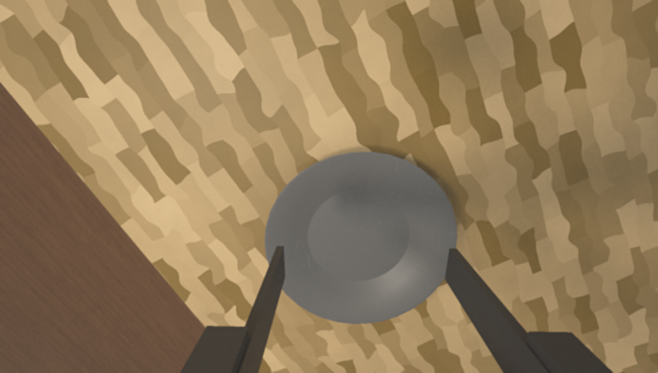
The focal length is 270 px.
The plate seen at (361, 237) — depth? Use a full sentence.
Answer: The z-distance from the camera to the plate seen at (361, 237) is 27.1 cm.
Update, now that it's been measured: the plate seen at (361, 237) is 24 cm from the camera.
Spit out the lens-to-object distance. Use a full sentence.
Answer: In camera coordinates, the plate seen at (361, 237) has a depth of 24 cm.
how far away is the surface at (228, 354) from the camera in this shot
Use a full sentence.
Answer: Along the camera's viewing axis, the surface at (228, 354) is 7.1 cm out.
